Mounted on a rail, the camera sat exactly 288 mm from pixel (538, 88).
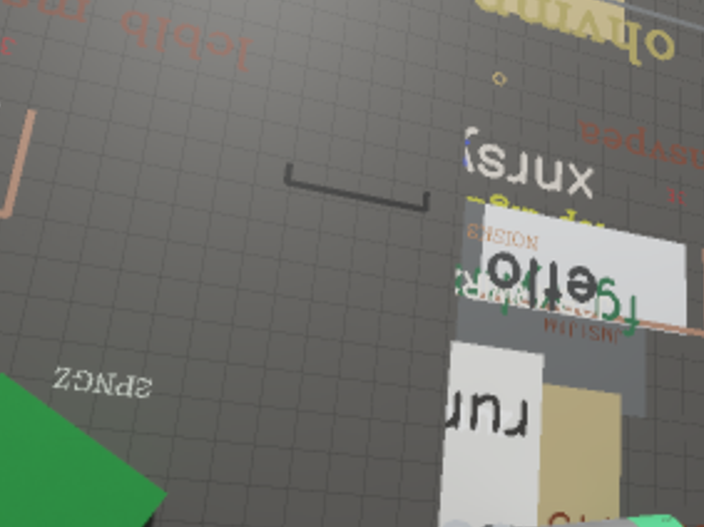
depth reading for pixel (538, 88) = 288 mm
